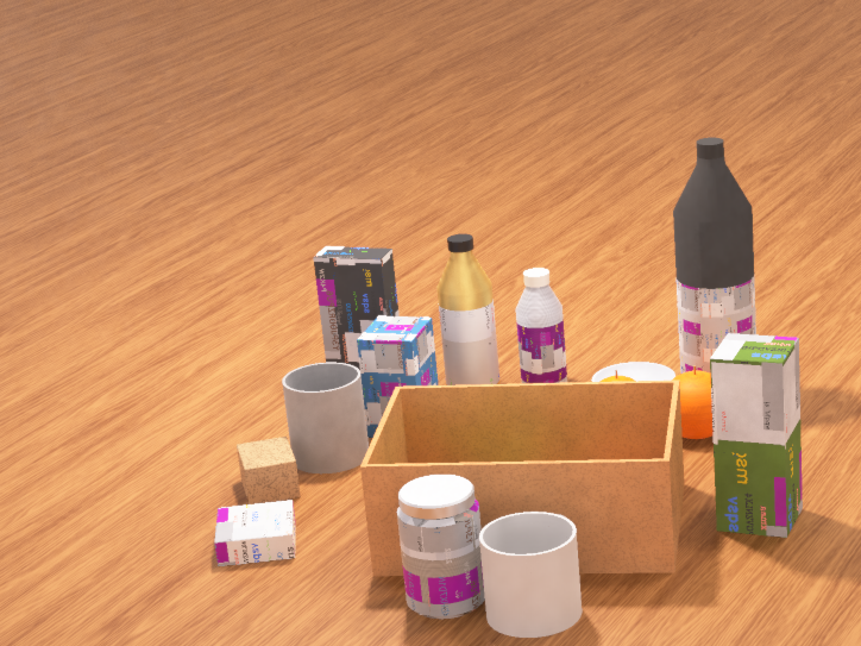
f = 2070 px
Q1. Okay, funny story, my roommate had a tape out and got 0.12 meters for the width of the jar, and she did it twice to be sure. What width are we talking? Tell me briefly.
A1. In reality, the jar is 0.12 meters wide.

